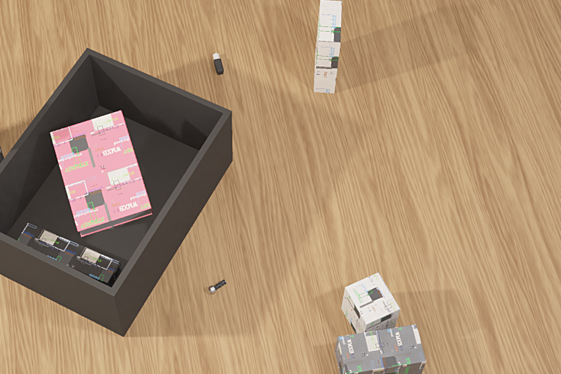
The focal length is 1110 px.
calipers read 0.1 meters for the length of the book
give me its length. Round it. 0.1 meters
